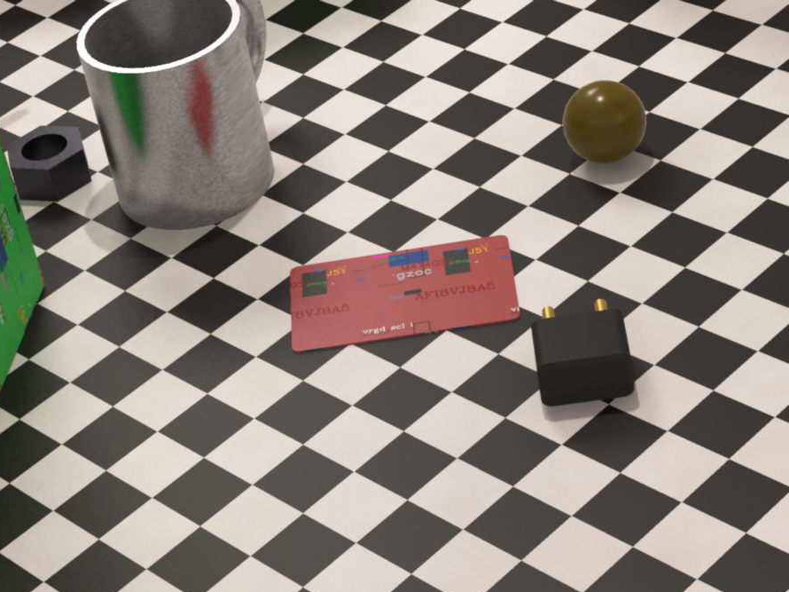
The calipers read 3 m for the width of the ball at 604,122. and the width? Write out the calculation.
3 m can't be right, so I'll go by the picture.
Distance ≈ 86.8 cm
Edge pixels: (563, 121), (645, 121)
Size in the image = 645 - 563 = 82 px
Focal length ≈ 2200 px
Physical size = distance × size in the image / focal length = 86.8 × 82 / 2200 = 3.2 cm
